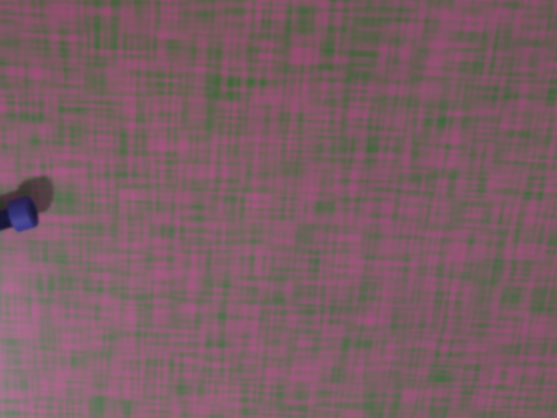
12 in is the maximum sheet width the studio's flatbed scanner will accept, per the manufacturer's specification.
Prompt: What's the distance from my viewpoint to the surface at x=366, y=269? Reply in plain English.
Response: The z-distance from the camera to the surface at x=366, y=269 is 8.7 in.

